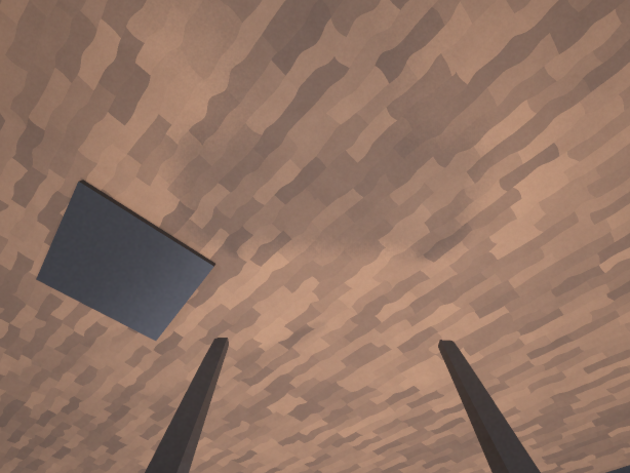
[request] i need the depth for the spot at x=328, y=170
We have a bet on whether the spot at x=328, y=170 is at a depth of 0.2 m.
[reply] Maybe 0.158 m.
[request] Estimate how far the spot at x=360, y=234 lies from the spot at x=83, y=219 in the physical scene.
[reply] Approximately 0.177 m.
